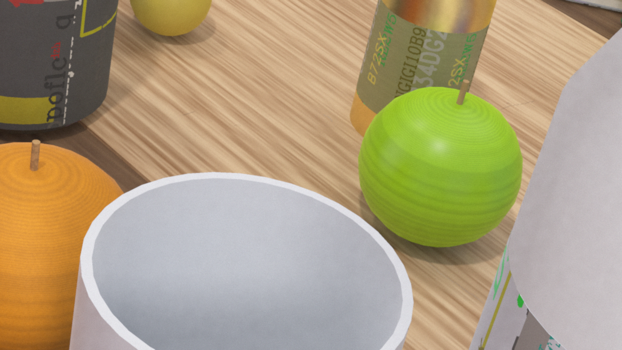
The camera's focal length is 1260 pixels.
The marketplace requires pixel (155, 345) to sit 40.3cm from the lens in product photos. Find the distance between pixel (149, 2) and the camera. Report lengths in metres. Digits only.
0.592
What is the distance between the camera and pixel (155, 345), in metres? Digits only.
0.407
